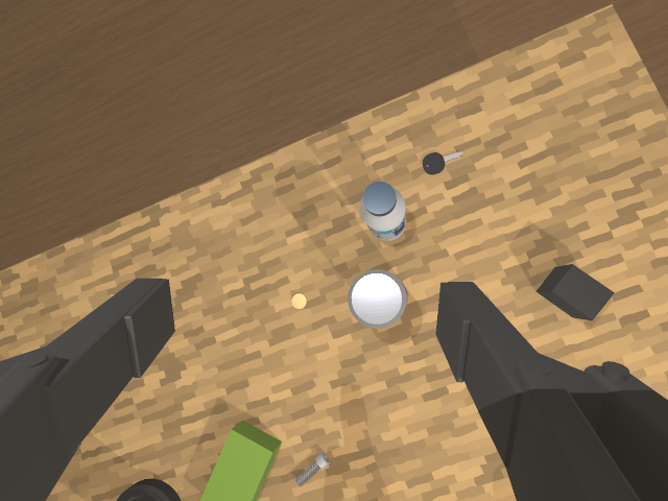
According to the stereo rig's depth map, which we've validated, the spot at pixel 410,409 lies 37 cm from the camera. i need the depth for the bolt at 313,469 Approximately 37.1 cm.
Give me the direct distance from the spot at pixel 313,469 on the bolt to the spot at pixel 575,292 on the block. Approximately 26.2 cm.
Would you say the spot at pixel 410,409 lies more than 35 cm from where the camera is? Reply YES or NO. YES.
